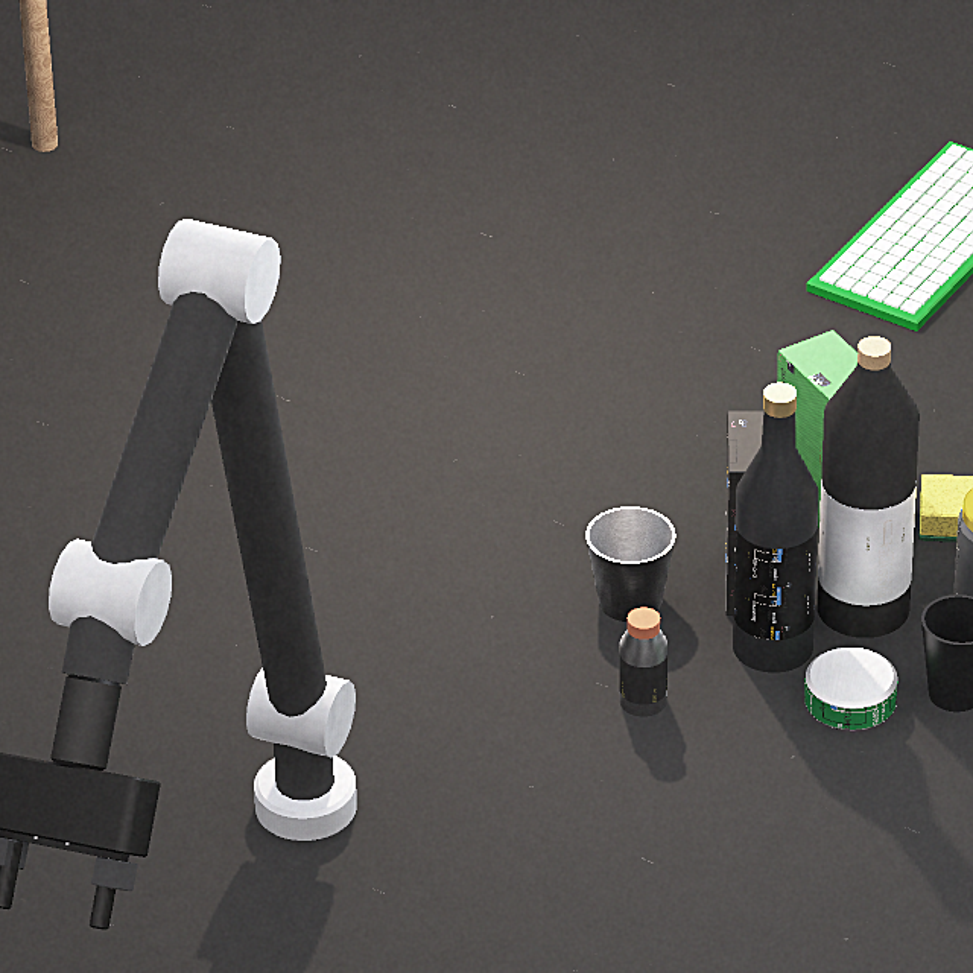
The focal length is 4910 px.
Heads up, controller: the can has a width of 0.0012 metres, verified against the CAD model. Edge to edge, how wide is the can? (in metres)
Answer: It looks closer to 0.08 metres, so I'd double-check that 0.0012 metres.
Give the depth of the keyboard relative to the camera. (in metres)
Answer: 5.1 metres
